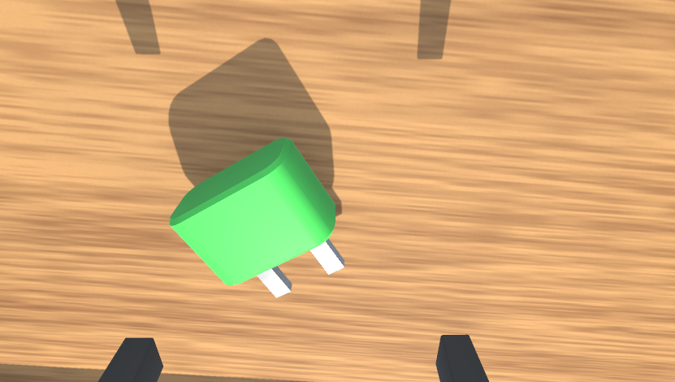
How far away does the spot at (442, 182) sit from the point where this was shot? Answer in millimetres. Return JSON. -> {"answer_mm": 137}
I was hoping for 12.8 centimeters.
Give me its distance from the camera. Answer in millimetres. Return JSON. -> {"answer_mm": 137}
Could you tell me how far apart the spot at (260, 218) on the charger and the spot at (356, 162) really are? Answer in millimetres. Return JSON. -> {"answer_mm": 38}
